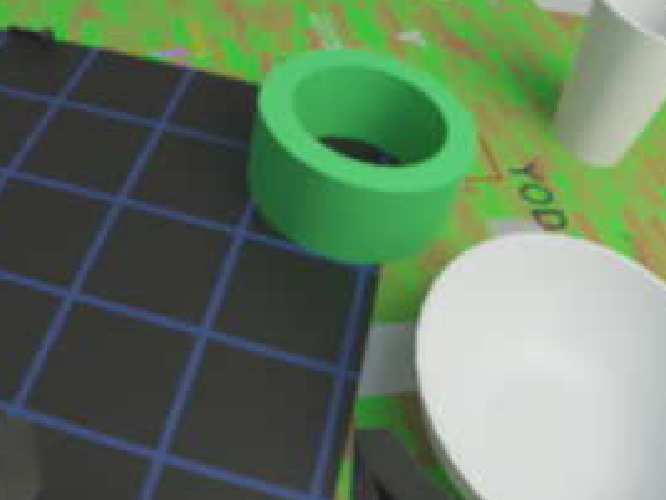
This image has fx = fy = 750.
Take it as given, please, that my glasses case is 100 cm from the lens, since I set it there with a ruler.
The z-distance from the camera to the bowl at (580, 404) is 32.5 cm.
